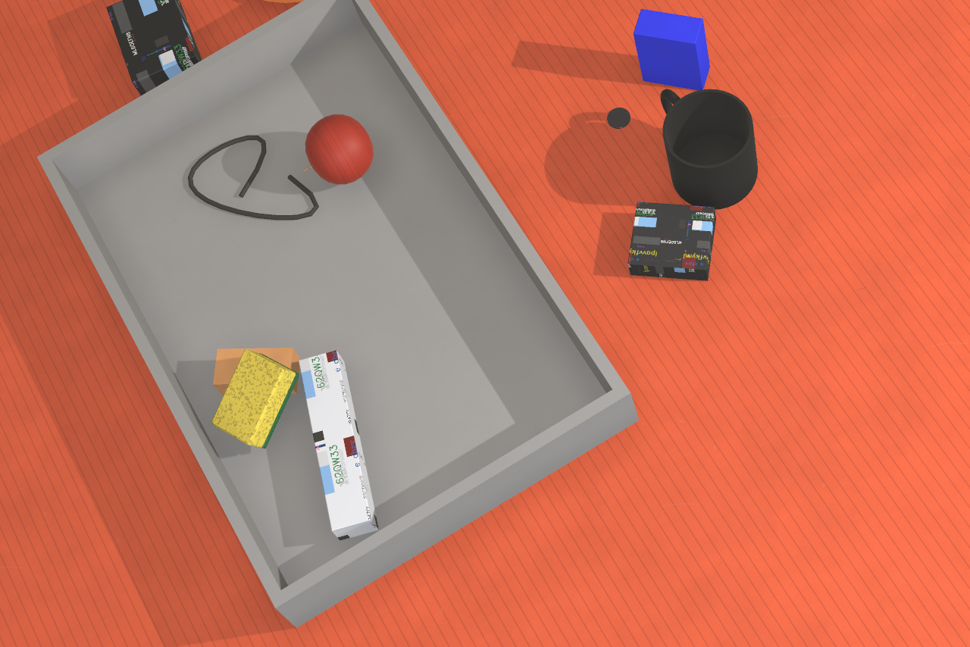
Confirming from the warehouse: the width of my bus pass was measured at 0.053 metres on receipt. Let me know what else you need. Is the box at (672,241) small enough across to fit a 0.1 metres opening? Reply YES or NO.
YES

